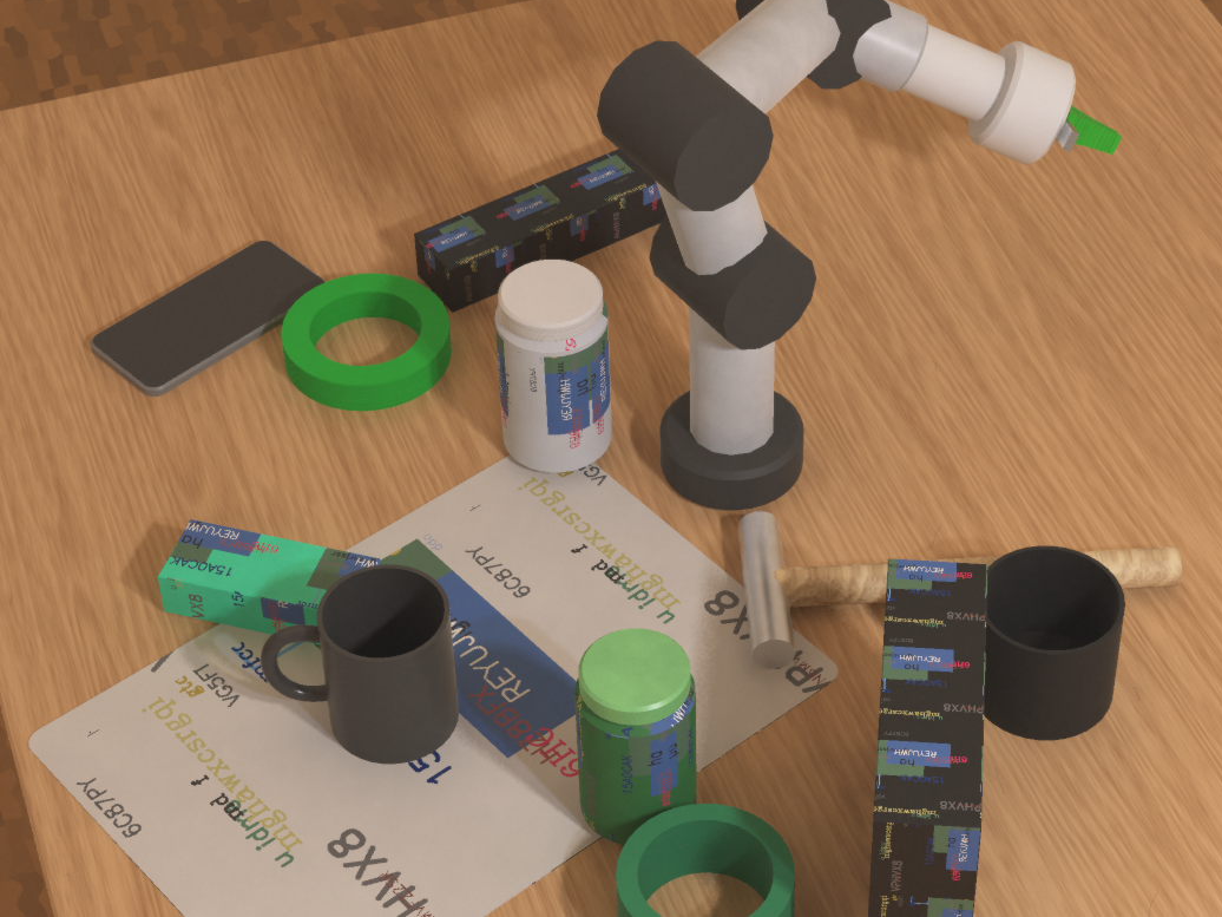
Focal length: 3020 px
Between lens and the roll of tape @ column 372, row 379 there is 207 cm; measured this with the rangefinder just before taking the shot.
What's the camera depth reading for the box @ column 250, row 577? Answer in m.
1.92 m
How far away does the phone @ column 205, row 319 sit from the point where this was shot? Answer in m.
2.14 m
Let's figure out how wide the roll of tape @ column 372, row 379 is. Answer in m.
0.11 m
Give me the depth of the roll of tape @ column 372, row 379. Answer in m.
2.07 m
